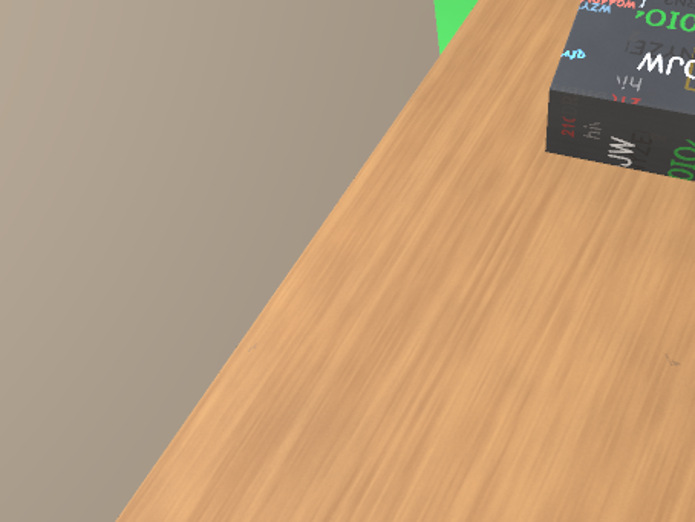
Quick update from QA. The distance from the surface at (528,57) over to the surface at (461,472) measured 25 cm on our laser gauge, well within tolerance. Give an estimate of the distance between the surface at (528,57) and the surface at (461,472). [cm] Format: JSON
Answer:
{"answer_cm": 25}
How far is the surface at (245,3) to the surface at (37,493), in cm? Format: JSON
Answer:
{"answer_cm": 55.8}
